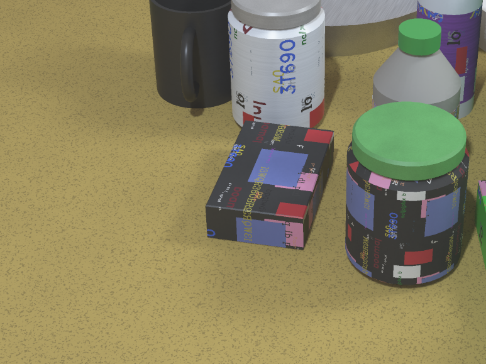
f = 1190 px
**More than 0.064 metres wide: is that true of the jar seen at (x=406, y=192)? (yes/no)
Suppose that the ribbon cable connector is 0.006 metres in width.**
yes

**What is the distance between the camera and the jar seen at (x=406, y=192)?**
roughly 0.774 metres

